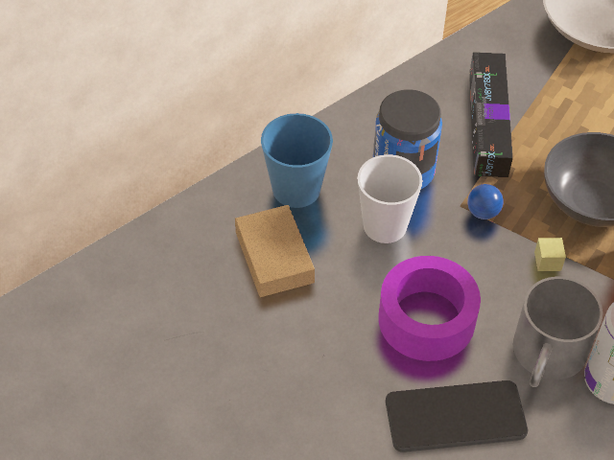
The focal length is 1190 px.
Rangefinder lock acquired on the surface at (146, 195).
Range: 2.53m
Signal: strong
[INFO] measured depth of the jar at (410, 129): 1.74m
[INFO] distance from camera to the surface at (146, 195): 2.53m
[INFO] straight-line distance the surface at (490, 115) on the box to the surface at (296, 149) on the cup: 0.31m
